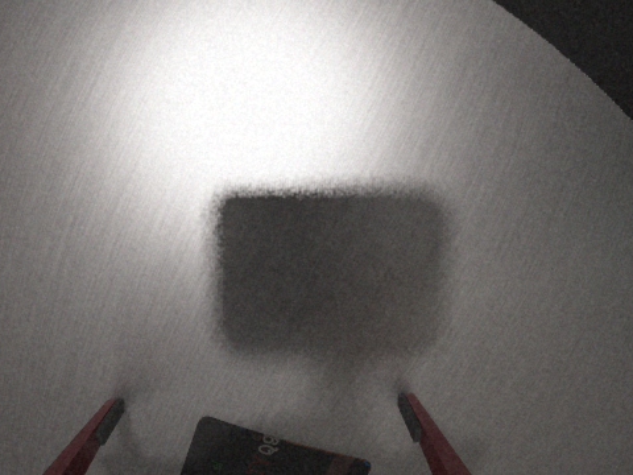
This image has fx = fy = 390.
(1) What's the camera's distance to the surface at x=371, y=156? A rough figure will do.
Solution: It's roughly 0.09 m from the lens.
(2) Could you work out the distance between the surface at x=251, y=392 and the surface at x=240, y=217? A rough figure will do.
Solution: Straight line: 0.05 m.
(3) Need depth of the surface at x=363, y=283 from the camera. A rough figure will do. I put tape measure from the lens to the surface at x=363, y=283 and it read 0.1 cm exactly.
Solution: About 0.1 m, going by the photo. Is 0.1 cm a typo?
